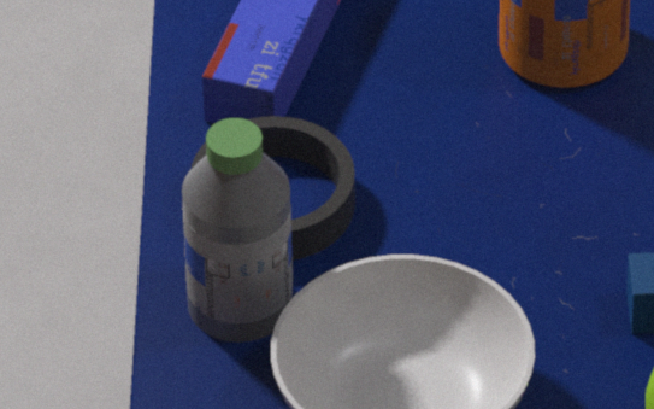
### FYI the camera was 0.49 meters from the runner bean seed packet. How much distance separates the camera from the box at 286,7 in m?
2.71

